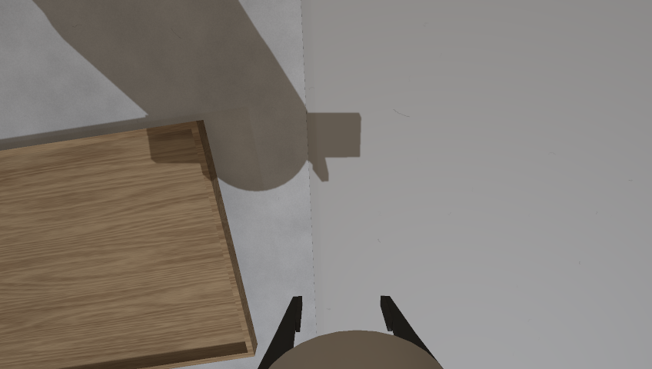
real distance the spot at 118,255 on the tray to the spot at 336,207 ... 6.5 in.
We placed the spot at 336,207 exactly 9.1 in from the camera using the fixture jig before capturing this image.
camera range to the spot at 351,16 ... 7.8 in.
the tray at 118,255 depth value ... 9 in.
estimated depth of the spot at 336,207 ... 9.1 in.
